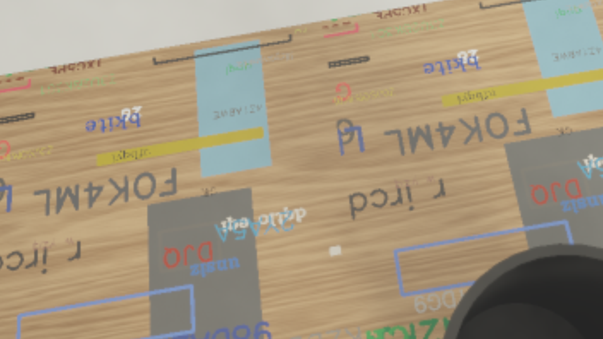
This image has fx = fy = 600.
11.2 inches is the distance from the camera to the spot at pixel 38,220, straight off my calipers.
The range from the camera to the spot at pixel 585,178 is 9.4 inches.
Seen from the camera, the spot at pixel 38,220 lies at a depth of 11.2 inches.
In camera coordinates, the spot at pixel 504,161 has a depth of 9.8 inches.
